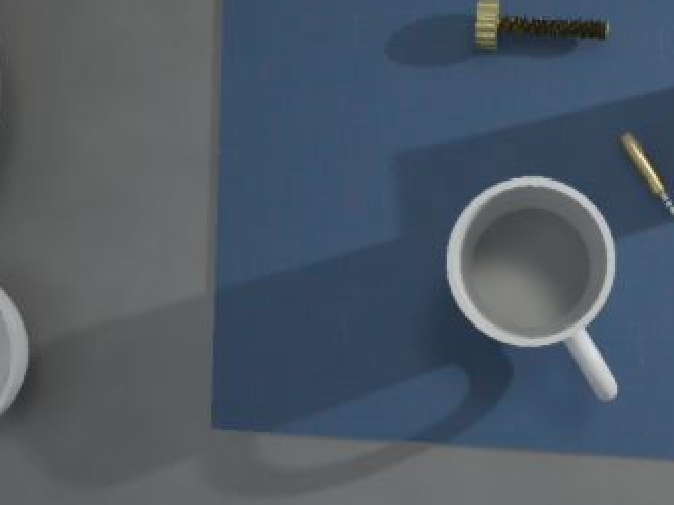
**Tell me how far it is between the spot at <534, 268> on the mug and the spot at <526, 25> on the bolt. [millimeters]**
118 millimetres

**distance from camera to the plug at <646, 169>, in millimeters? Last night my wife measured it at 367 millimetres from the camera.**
367 millimetres

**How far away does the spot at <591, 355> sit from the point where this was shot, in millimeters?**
300 millimetres

